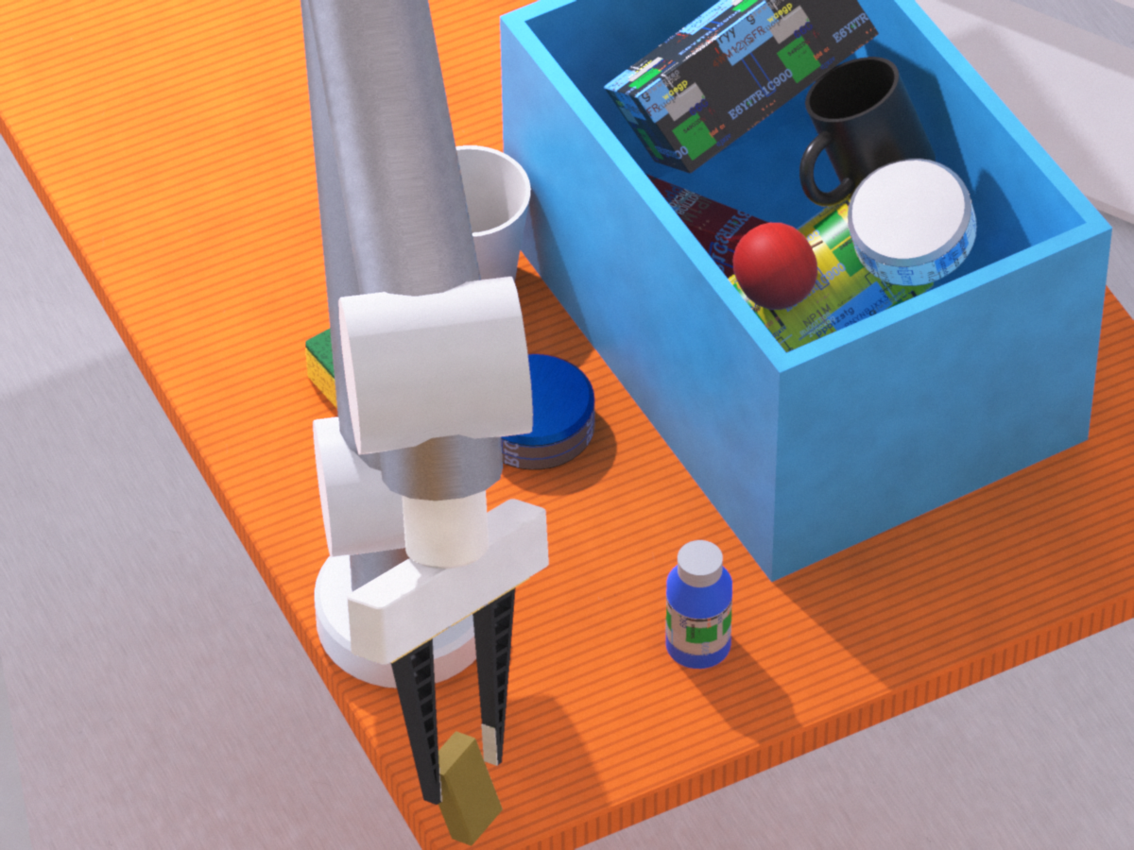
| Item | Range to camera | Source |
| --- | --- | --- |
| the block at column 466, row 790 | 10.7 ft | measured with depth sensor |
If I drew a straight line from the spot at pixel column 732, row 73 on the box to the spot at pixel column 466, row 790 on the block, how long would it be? 2.4 ft
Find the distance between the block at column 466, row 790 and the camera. 10.7 ft
